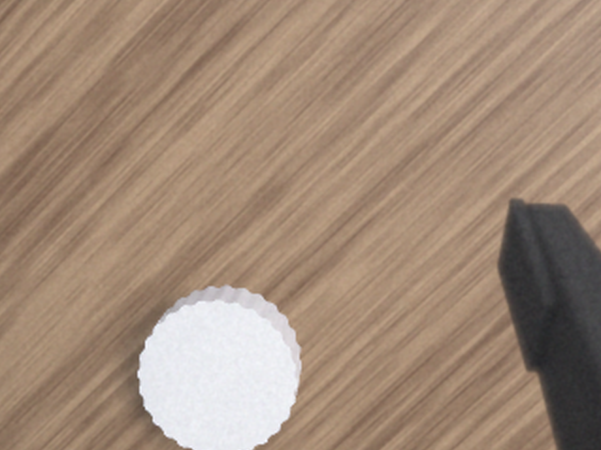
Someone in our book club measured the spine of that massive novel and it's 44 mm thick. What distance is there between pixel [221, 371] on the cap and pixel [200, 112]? It comes to 78 mm.
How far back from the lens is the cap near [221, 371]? Roughly 357 mm from the viewpoint.
